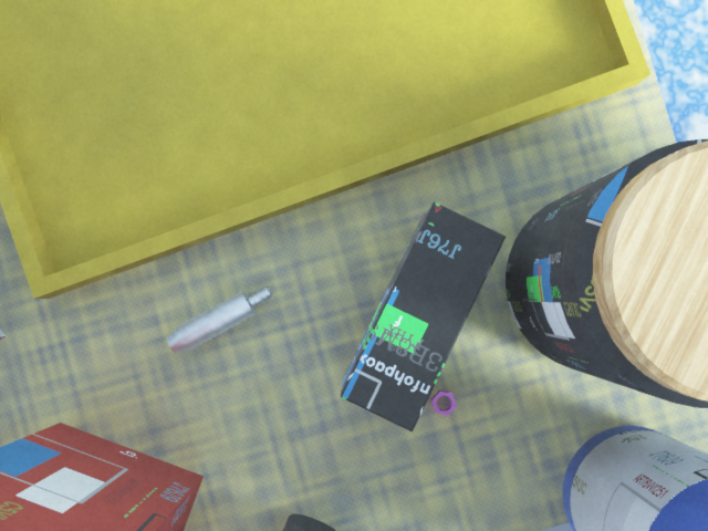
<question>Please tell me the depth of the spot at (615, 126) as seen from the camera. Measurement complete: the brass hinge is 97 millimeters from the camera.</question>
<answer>Around 396 millimeters</answer>
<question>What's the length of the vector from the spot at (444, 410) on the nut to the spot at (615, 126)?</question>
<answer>Around 149 millimeters</answer>
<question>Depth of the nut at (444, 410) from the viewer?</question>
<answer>Around 387 millimeters</answer>
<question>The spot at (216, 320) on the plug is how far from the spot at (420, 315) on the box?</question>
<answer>Around 106 millimeters</answer>
